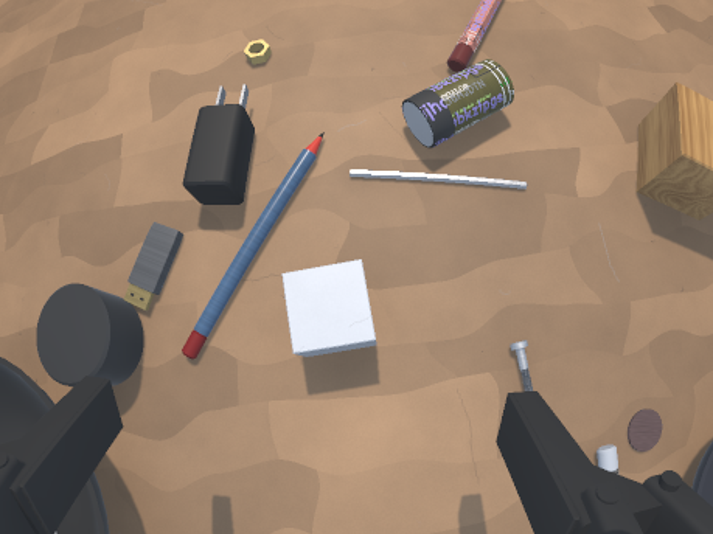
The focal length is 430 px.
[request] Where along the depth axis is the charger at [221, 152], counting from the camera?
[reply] 179 millimeters
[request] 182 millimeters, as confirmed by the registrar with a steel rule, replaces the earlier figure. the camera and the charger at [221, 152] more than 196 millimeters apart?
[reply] No
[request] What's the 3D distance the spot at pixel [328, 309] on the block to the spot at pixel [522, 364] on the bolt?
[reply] 87 millimeters
